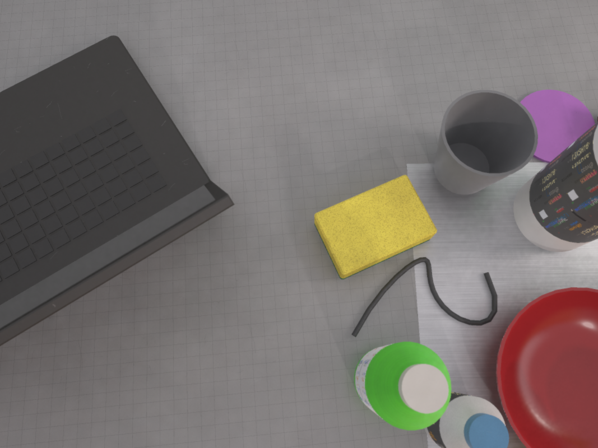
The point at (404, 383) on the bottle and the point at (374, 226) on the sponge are 8 inches apart.
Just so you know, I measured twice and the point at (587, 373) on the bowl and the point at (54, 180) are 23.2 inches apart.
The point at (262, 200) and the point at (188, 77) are 7.2 inches apart.
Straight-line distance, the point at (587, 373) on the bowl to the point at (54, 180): 23.2 inches.
